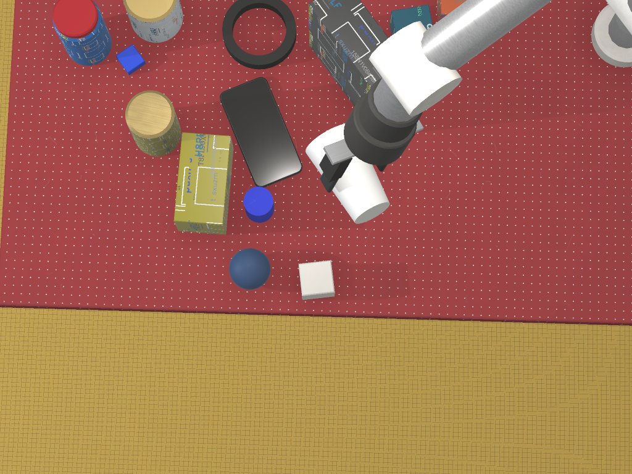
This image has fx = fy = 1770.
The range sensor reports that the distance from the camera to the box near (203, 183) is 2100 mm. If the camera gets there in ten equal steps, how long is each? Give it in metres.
0.21 metres
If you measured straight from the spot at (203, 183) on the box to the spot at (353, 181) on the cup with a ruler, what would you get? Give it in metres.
0.32 metres
